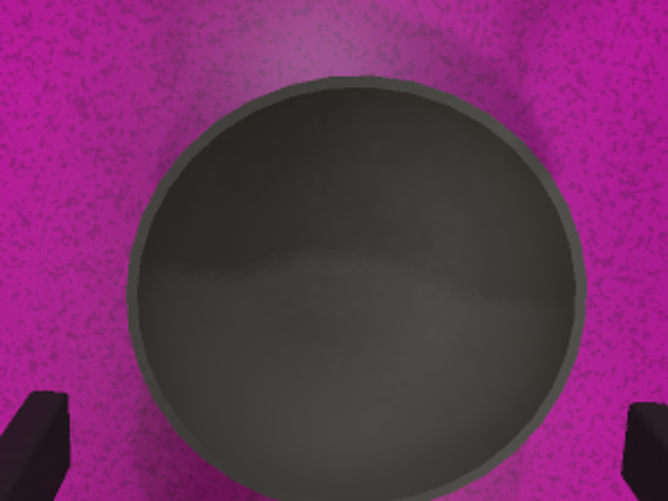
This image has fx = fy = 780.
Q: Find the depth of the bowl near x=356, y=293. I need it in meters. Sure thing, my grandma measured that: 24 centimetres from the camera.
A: 0.24
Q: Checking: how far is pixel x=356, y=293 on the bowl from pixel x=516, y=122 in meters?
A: 0.07
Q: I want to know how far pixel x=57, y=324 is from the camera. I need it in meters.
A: 0.244
